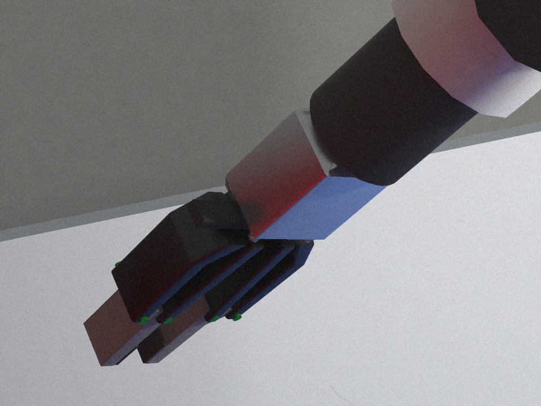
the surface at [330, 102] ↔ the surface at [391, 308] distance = 21.9 inches
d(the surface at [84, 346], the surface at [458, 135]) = 82.6 inches
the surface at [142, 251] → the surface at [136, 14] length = 85.6 inches
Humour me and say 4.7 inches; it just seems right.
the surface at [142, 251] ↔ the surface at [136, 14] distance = 85.6 inches
